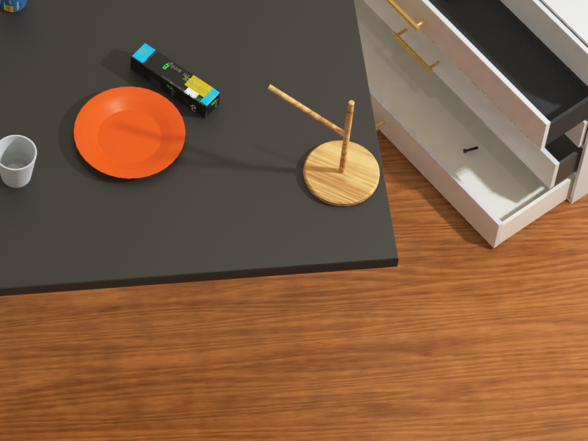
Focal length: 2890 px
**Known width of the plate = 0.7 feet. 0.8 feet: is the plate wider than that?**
No.

